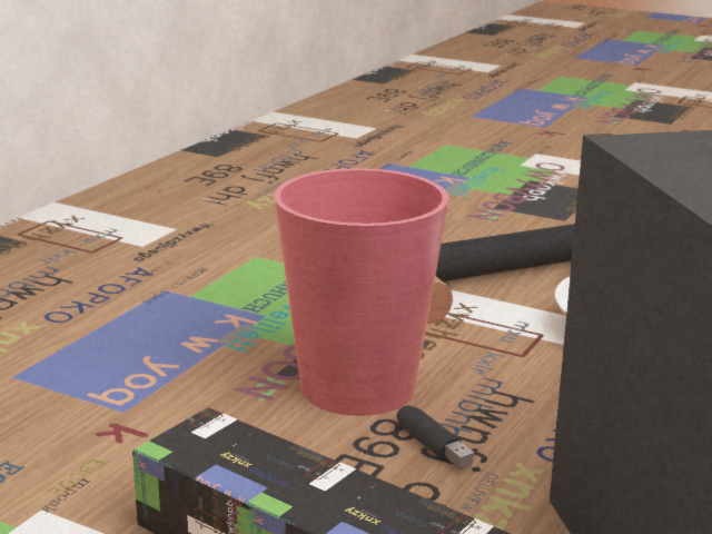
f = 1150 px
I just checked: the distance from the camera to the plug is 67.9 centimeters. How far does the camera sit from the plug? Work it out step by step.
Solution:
Depth ≈ 67.9 cm, as given
No estimate is needed, so the answer is 67.9 cm.
